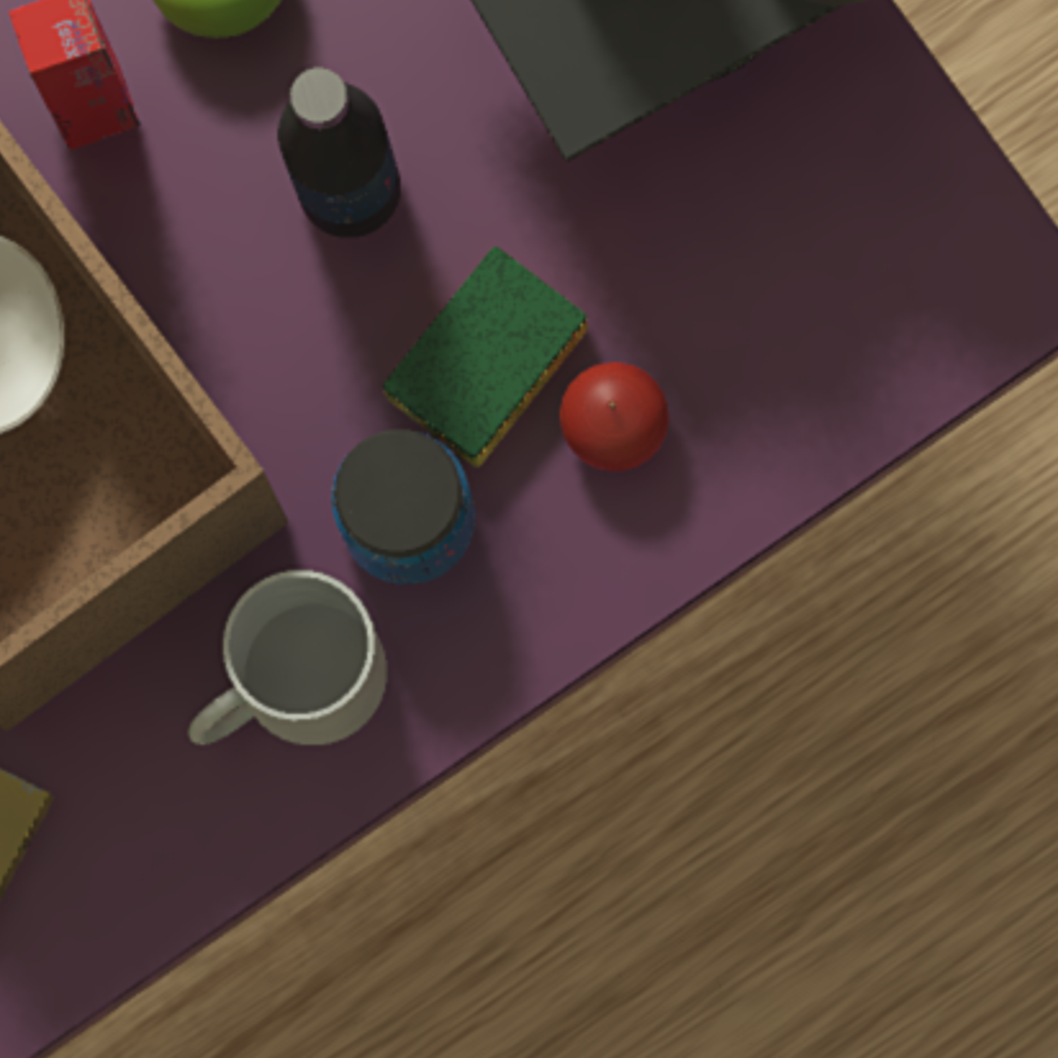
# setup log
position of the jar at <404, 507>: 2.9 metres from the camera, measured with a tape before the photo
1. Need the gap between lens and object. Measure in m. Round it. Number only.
2.9
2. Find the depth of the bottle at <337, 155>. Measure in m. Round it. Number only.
2.9
